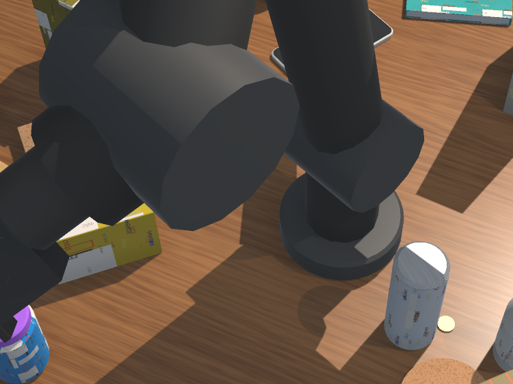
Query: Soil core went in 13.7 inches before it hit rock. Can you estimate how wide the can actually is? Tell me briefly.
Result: The width of the can is 2 inches.
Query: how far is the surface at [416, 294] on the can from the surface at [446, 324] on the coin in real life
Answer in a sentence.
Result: The 3D distance between the surface at [446, 324] on the coin and the surface at [416, 294] on the can comes to 5.1 inches.
